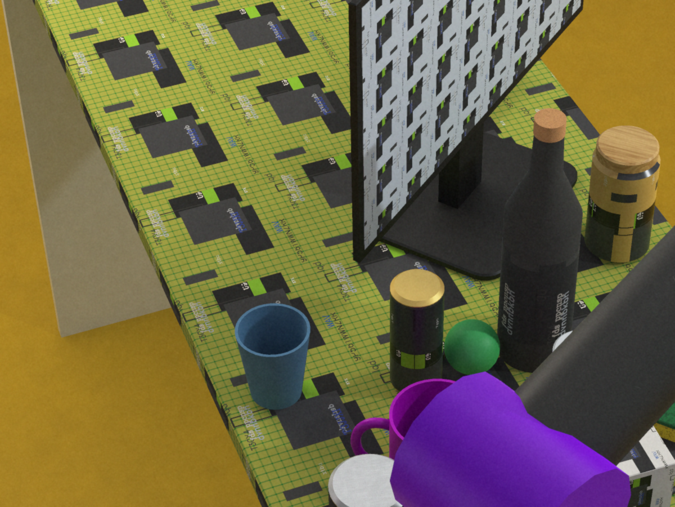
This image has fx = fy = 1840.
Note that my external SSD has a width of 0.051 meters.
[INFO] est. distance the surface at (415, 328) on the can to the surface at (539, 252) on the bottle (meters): 0.14
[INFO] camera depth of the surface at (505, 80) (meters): 2.01
